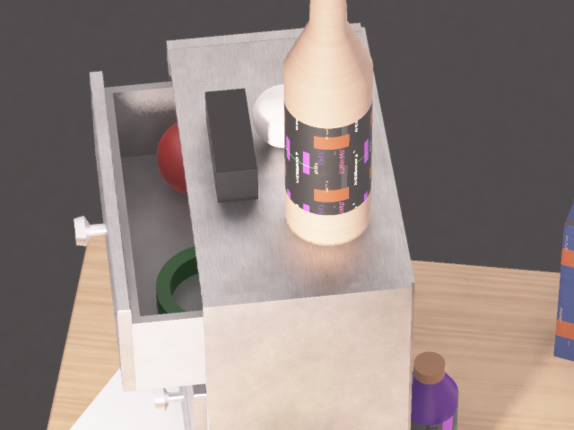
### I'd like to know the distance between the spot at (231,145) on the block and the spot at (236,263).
The spot at (231,145) on the block and the spot at (236,263) are 0.4 ft apart.

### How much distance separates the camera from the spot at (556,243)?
The scene depth at the spot at (556,243) is 14.3 ft.

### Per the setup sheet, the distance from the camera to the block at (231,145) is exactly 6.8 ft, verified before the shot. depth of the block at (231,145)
The distance from the camera to the block at (231,145) is 6.8 ft.

